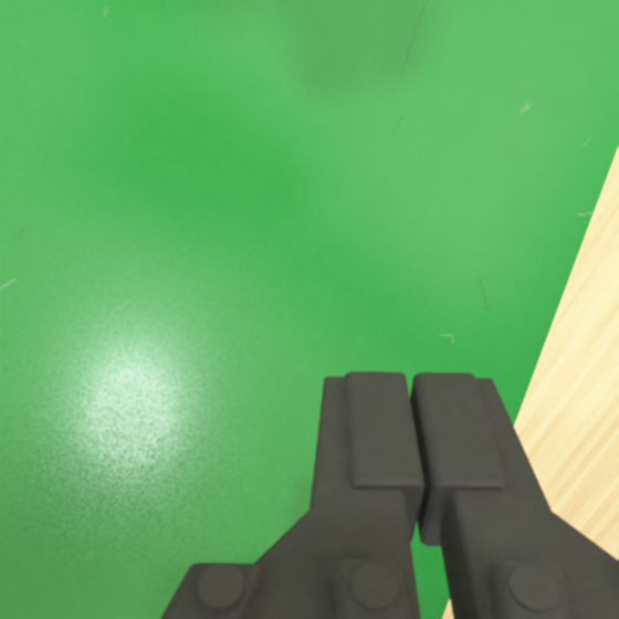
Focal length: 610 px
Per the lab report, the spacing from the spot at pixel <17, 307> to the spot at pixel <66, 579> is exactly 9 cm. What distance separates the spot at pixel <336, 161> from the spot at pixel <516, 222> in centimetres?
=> 5.1
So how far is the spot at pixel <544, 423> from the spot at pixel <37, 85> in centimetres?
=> 16.7
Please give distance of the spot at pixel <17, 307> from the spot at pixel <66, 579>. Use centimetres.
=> 9
